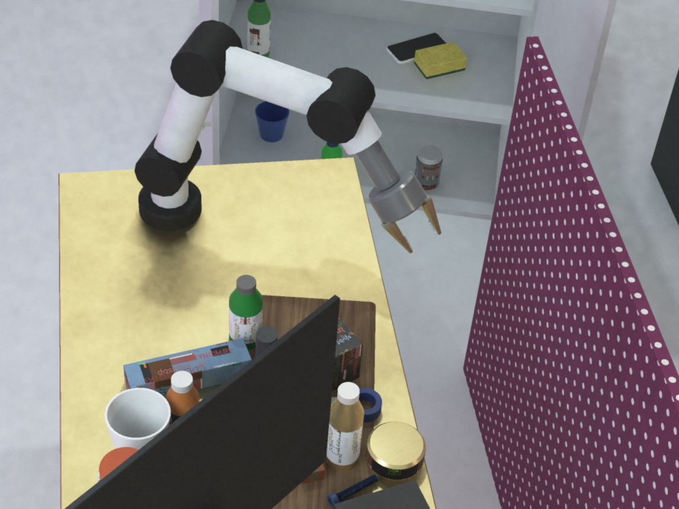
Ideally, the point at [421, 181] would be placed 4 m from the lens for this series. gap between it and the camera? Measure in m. The camera sees the point at [421, 181] at a depth of 3.29 m.
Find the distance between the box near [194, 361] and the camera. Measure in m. The camera depth at the box near [194, 361] is 2.03 m.
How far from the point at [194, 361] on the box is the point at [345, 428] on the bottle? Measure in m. Going straight from the point at [345, 428] on the bottle to the point at [194, 361] on the box covers 0.28 m.
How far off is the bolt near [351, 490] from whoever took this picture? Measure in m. The camera is separated from the bolt near [351, 490] by 1.91 m.
